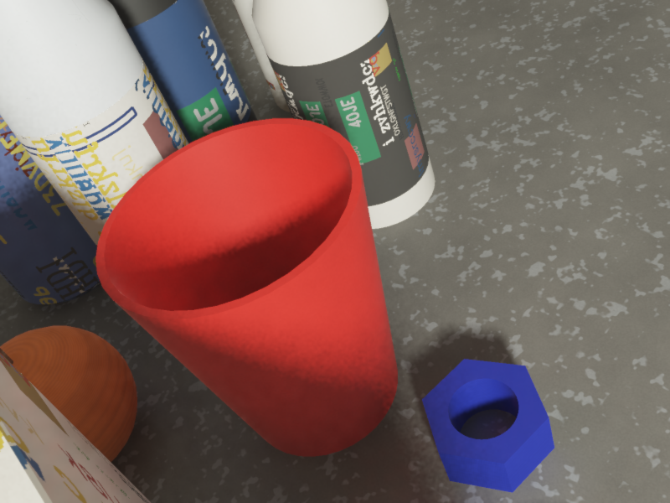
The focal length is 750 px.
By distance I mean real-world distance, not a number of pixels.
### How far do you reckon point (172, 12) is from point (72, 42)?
Taking depth into account, point (172, 12) and point (72, 42) are 79 millimetres apart.

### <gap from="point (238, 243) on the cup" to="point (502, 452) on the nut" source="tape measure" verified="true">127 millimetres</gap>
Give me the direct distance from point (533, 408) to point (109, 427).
In the real scene, point (533, 408) and point (109, 427) are separated by 159 millimetres, point to point.

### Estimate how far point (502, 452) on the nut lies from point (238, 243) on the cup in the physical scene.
The straight-line distance between point (238, 243) on the cup and point (502, 452) on the nut is 127 millimetres.

